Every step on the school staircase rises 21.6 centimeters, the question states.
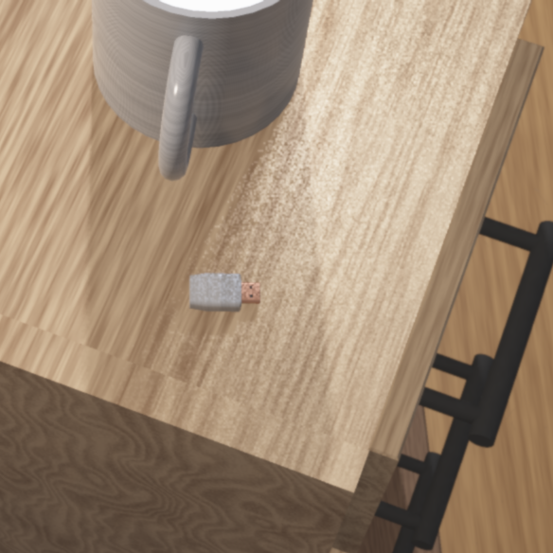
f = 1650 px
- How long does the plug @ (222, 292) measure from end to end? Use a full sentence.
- The span of the plug @ (222, 292) along its longest direction is 2.6 centimeters.
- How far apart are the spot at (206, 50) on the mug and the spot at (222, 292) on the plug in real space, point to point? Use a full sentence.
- A string stretched from the spot at (206, 50) on the mug to the spot at (222, 292) on the plug would measure 8.6 centimeters.
